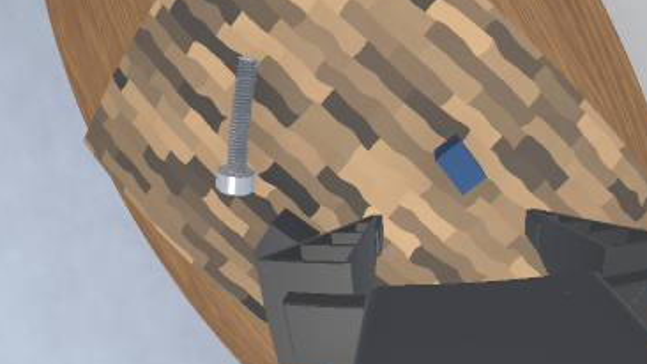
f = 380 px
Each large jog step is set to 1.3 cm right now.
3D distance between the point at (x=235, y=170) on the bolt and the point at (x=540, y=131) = 28 cm
